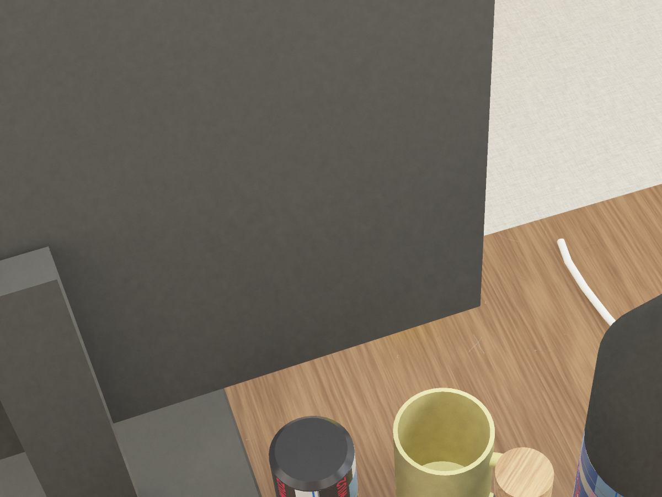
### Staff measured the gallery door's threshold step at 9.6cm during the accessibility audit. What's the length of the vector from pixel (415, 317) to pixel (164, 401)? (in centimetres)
18cm.

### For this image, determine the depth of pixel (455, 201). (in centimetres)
78.8cm.

